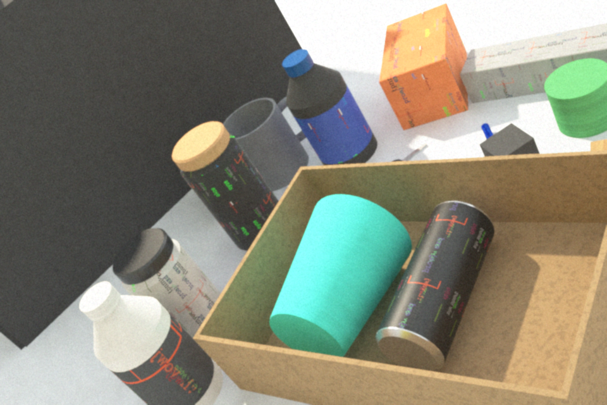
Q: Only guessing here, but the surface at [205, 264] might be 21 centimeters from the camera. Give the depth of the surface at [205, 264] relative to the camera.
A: Approx. 77.9 centimeters.
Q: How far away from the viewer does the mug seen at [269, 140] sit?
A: Approx. 78 centimeters.
